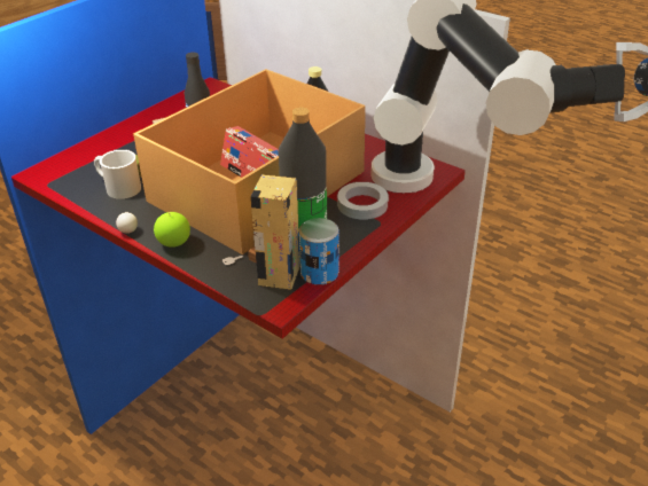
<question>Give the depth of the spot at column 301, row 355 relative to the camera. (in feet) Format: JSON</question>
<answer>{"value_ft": 8.4}</answer>
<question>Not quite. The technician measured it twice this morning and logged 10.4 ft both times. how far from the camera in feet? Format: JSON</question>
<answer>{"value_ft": 10.4}</answer>
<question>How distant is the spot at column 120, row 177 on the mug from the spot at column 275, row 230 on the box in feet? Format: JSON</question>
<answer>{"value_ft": 1.9}</answer>
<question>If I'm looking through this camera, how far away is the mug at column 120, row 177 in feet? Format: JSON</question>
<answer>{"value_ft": 6.6}</answer>
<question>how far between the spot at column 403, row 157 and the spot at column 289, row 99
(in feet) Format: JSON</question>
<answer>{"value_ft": 1.3}</answer>
